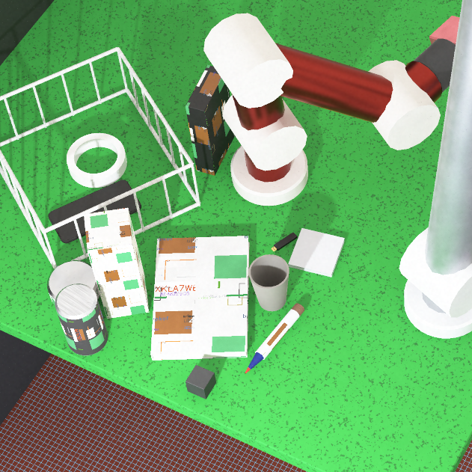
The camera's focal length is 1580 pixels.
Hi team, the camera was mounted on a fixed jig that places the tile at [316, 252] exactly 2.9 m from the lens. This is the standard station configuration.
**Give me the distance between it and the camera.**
2.9 m.

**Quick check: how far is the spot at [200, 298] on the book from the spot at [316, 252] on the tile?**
0.23 m.

